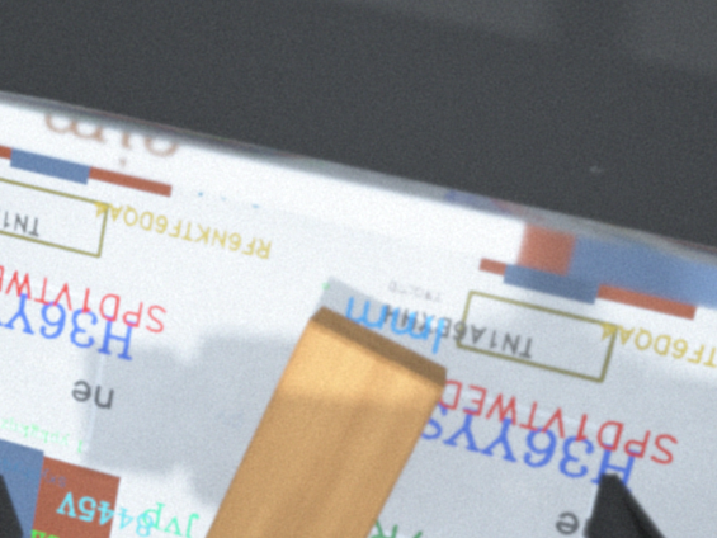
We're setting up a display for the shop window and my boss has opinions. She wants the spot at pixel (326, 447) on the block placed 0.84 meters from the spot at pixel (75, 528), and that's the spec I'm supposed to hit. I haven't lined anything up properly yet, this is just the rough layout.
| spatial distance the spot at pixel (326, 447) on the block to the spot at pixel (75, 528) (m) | 0.07 |
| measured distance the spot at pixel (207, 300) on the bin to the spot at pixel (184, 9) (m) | 0.061 |
